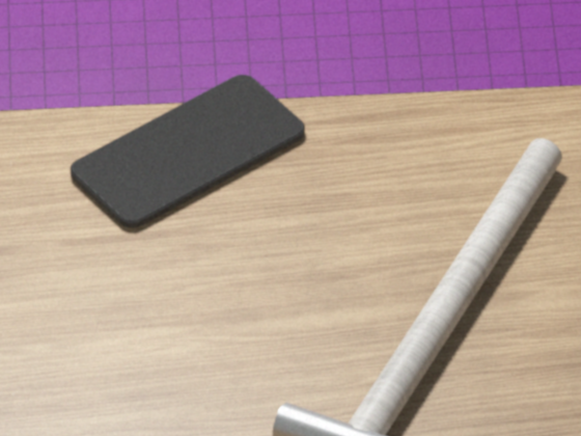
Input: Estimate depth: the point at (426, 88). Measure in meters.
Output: 4.21m
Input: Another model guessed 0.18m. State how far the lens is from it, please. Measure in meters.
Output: 4.21m
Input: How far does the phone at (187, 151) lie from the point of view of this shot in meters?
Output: 4.15m
